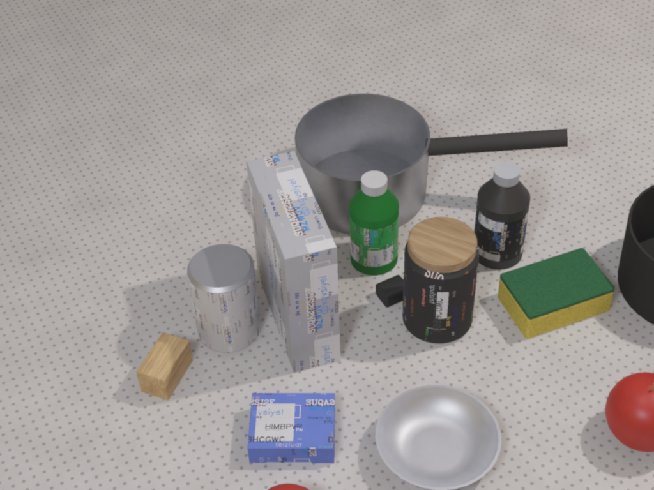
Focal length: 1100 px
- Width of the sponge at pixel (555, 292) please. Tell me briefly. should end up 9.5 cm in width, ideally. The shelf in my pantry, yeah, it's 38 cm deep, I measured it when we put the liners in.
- It measures about 8.1 cm.
